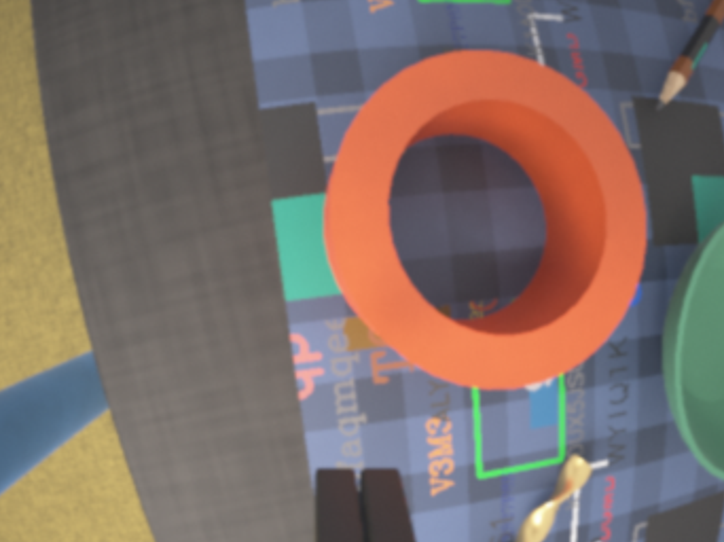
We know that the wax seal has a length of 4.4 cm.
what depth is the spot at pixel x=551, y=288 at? 19.1 cm.
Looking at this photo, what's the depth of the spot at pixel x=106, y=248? 19.4 cm.
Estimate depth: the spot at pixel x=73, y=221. 19.2 cm.
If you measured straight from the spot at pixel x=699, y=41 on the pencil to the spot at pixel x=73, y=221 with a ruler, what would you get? 30.5 cm.
